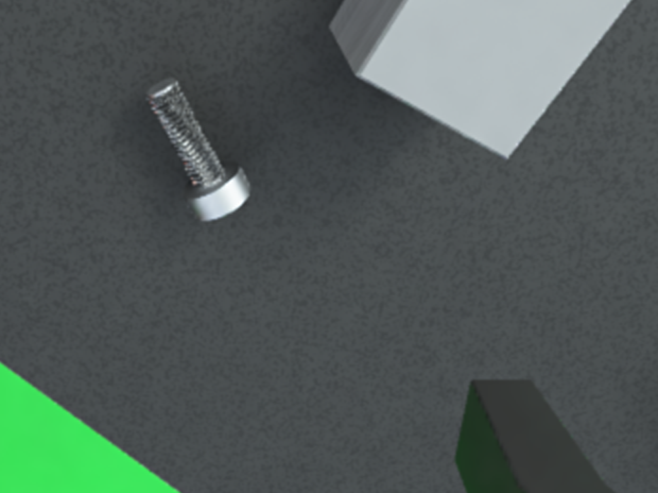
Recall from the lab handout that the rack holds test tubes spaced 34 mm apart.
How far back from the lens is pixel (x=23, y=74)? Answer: About 230 mm
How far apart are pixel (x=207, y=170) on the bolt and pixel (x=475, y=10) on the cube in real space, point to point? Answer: About 85 mm
